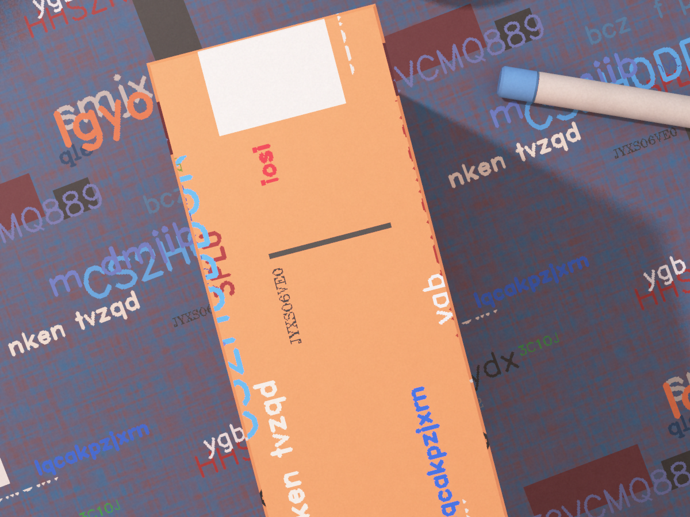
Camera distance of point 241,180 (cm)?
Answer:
40
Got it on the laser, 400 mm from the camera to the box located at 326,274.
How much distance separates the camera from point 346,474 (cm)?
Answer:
40.2
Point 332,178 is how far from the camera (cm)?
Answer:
39.9
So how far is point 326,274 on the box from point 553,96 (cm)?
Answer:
23.1
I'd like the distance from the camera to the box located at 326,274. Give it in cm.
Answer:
40
